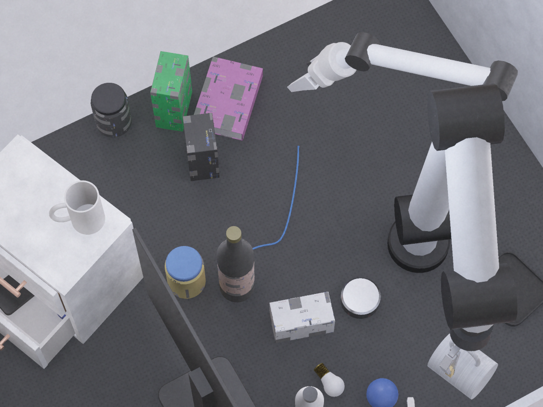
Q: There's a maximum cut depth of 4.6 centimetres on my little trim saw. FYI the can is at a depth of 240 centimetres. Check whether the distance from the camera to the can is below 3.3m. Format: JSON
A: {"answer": true}
